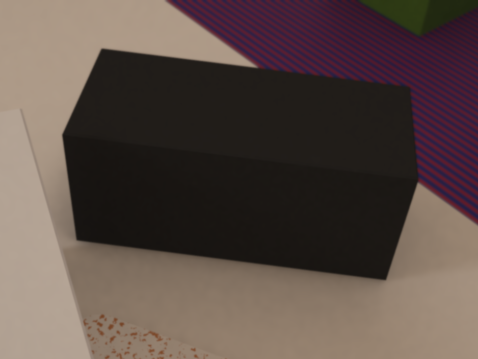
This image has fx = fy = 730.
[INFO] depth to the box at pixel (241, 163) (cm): 27
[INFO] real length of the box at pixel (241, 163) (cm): 13
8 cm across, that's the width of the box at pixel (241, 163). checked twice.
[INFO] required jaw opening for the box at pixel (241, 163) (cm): 8
